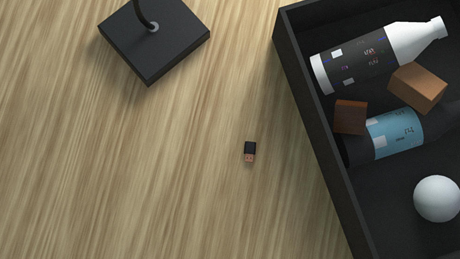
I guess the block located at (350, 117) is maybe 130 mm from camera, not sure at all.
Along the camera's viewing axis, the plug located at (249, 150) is 1062 mm out.
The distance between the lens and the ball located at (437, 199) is 984 mm.
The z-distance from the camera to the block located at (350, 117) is 988 mm.
